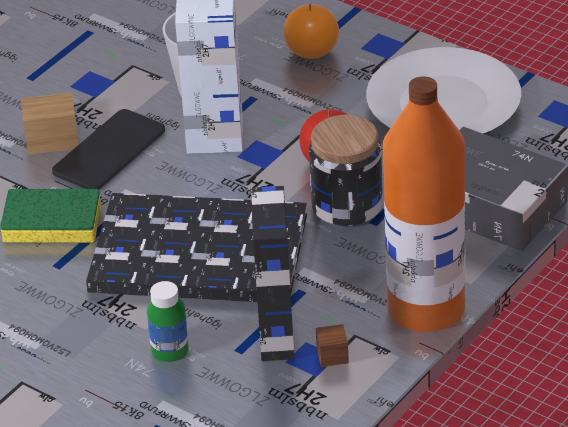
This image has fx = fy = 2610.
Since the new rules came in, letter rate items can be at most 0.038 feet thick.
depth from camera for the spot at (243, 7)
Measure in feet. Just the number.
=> 11.2
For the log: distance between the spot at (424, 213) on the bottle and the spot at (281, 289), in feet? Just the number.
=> 0.6
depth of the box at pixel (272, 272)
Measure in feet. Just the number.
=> 9.2
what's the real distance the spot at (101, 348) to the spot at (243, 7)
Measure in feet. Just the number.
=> 2.2
